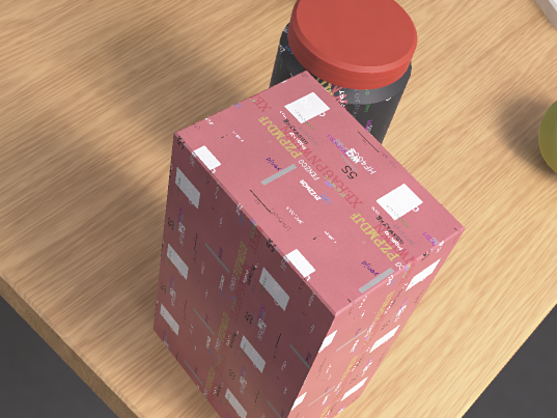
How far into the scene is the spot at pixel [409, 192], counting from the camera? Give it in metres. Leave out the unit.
0.31
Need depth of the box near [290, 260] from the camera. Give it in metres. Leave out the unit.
0.29
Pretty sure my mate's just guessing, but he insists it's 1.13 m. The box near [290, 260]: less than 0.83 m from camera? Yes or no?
Yes
